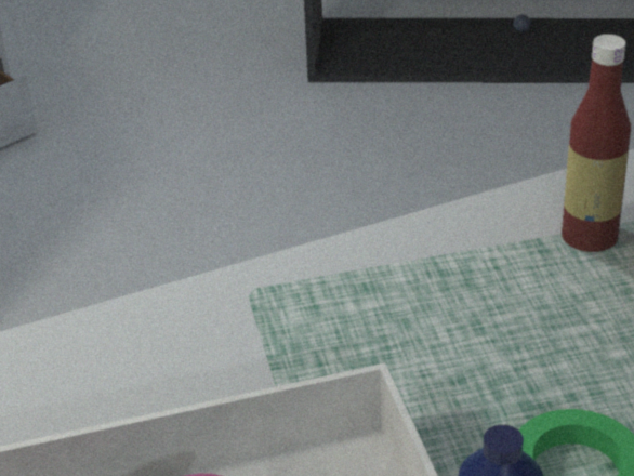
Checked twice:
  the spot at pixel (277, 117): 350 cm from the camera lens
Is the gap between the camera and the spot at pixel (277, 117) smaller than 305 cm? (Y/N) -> N
